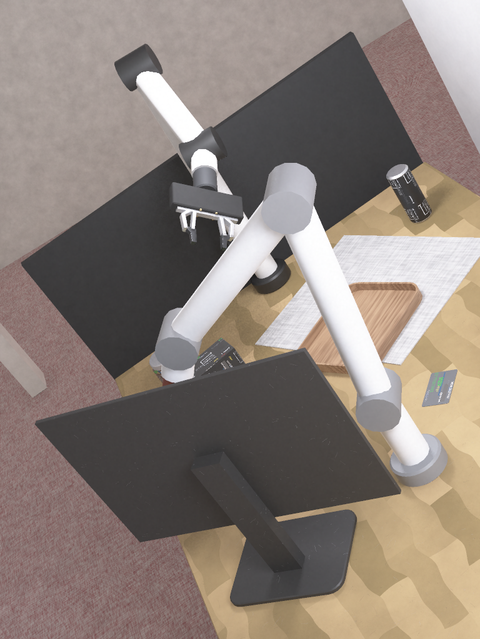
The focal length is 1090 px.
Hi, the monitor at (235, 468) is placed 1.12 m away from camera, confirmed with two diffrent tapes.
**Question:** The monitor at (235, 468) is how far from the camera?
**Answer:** 1.12 m

